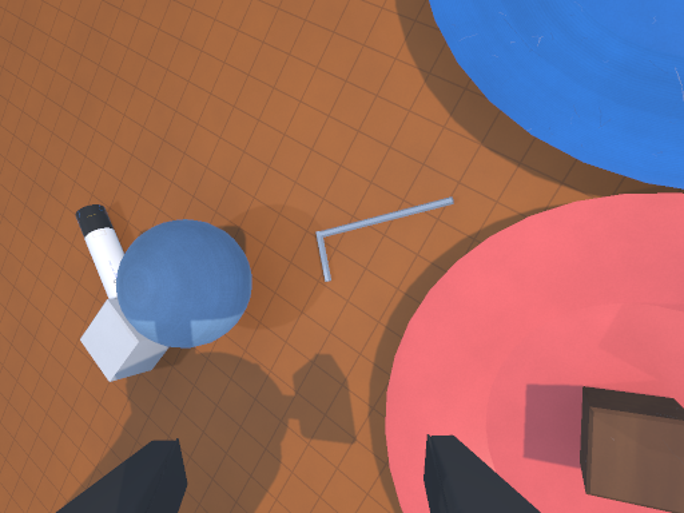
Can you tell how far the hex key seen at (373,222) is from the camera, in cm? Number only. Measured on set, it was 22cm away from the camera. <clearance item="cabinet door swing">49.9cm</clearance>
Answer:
22
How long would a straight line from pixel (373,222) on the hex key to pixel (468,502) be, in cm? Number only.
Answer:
14.7
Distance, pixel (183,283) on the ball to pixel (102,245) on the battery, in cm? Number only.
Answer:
10.9
